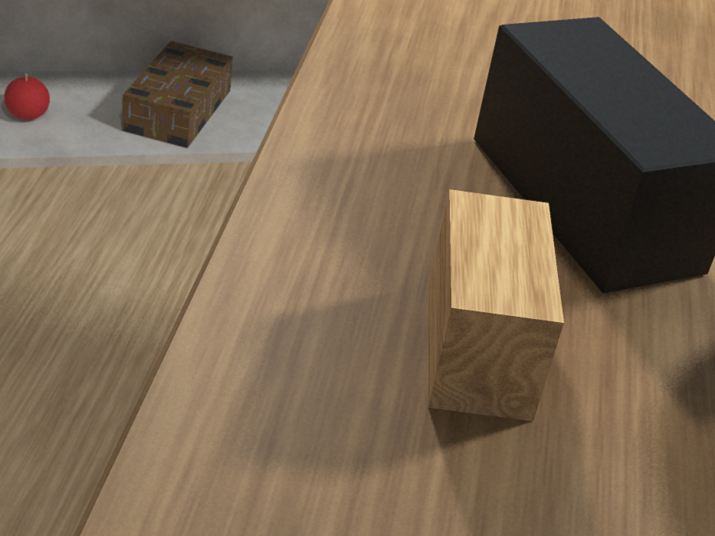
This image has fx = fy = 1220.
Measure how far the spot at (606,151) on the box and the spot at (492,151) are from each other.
67mm
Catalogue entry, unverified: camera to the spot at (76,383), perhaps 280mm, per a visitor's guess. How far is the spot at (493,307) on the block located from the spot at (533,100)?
108mm
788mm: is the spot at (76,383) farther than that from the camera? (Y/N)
Y
